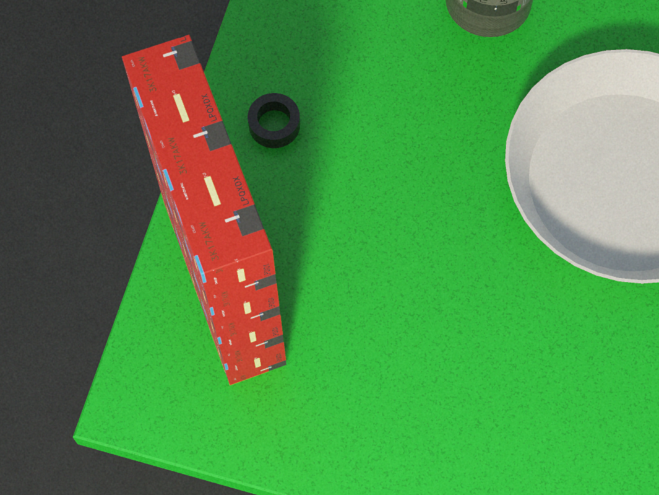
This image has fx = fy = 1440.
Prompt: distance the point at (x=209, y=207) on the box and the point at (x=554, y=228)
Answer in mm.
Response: 423 millimetres

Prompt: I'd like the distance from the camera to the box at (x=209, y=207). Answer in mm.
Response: 1059 millimetres

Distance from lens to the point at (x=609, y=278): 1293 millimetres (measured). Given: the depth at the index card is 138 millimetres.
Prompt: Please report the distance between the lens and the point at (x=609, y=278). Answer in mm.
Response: 1293 millimetres

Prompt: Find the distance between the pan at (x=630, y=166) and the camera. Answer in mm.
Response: 1379 millimetres

